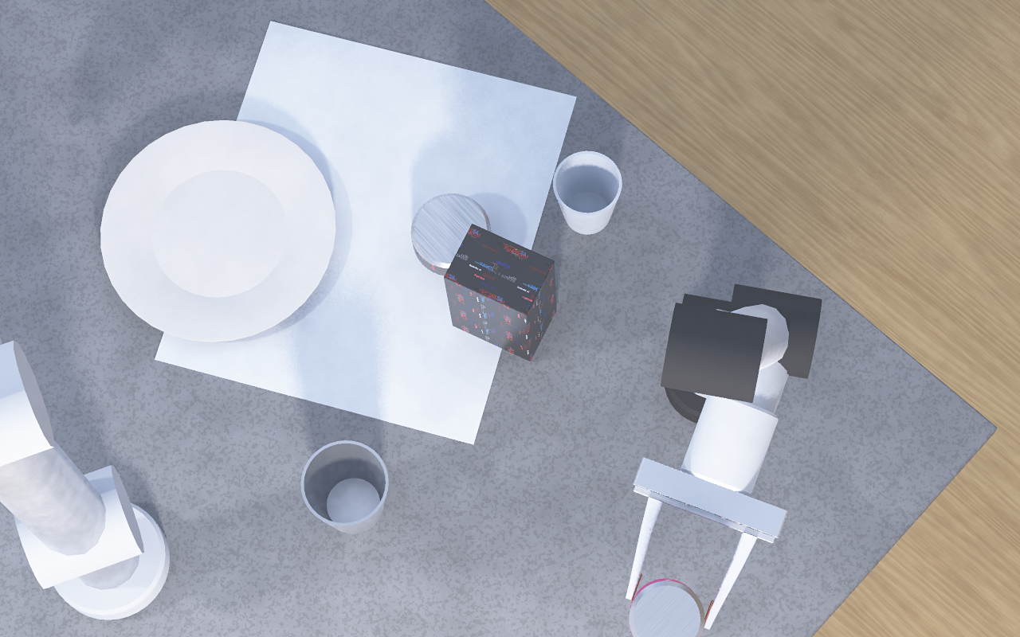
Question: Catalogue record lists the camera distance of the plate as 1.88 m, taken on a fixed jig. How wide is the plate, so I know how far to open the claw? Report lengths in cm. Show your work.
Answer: Distance from the camera = 188.0 cm (your figure)
Edges: (100, 231), (335, 231)
Apparent span = 335 − 100 = 235 px
Focal length ≈ 2350 px
True span = distance from the camera × apparent span ÷ focal length = 188.0 × 235 ÷ 2350 = 18.8 cm
